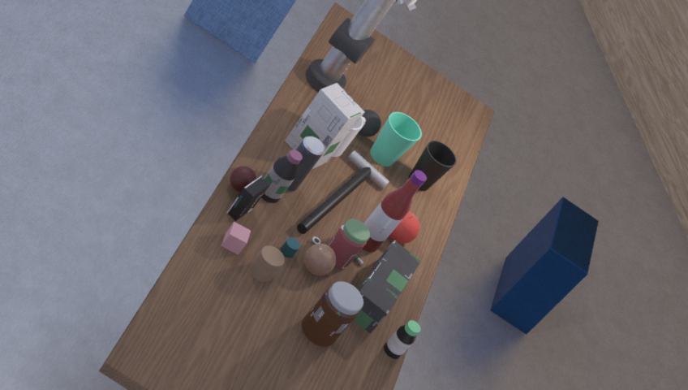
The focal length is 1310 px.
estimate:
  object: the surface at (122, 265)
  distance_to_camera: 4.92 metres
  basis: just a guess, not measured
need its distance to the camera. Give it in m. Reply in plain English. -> About 3.61 metres from the camera.
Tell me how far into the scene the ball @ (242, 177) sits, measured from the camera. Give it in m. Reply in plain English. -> Depth: 2.77 metres.
